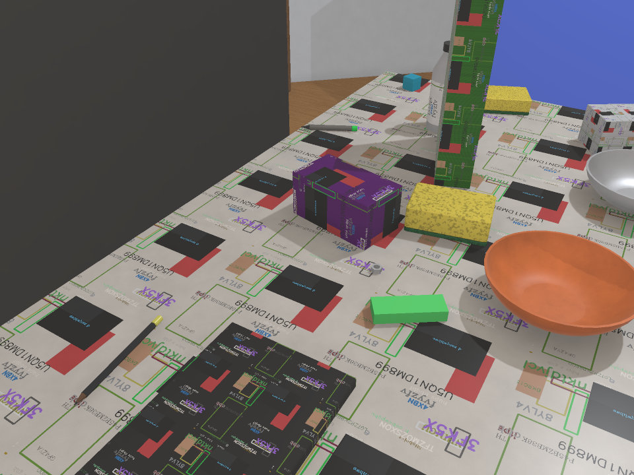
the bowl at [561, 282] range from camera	0.71 m.
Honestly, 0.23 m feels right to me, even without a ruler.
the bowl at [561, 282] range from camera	0.71 m.
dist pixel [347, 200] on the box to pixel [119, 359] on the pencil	0.34 m.
